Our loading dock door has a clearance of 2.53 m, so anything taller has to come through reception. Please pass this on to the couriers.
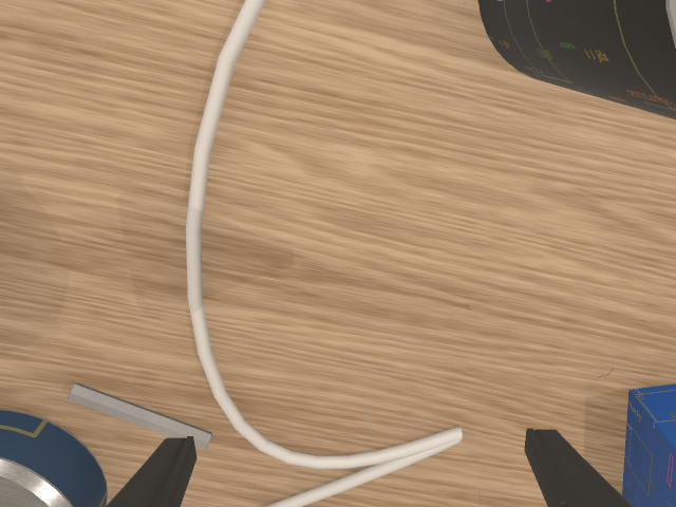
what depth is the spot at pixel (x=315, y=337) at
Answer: 0.236 m
